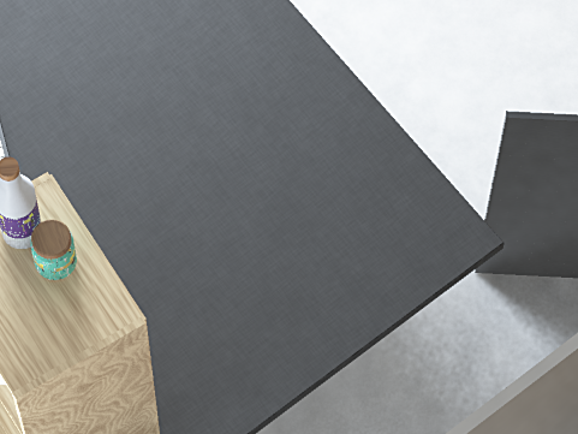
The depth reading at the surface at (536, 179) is 4.8 metres.
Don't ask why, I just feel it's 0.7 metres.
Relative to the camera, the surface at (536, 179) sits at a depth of 4.8 metres.
